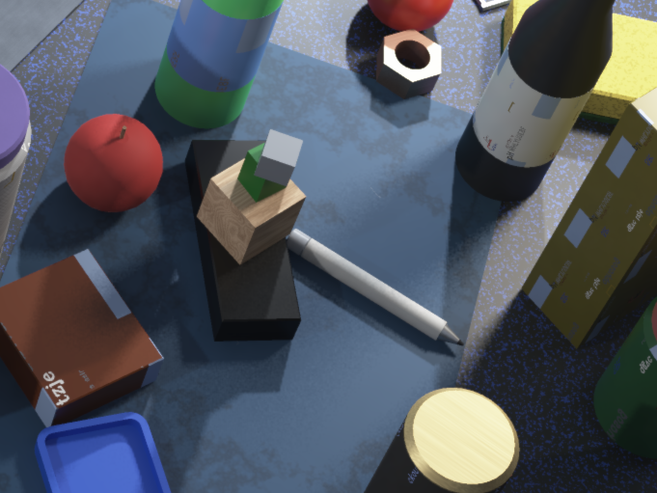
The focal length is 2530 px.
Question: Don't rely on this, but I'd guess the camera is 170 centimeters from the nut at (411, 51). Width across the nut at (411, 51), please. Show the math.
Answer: Depth ~ 166.3 cm
Edge pixels: (381, 46), (436, 81)
Size in the image = sqrt((436 - 381)**2 + (81 - 46)**2) = 65 px
Physical size = depth * size in the image / focal length = 166.3 * 65 / 2530 = 4.3 cm
